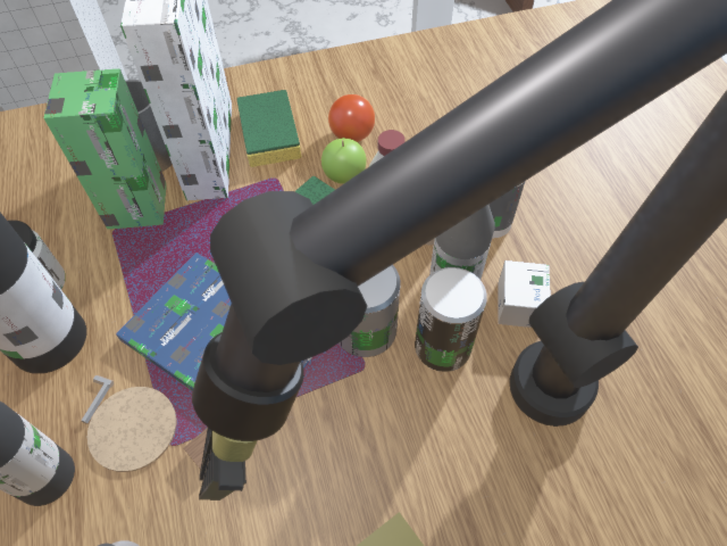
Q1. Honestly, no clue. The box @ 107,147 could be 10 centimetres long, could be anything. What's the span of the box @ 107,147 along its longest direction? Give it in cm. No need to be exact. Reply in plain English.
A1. Along its longest axis, the box @ 107,147 measures 21 centimetres.

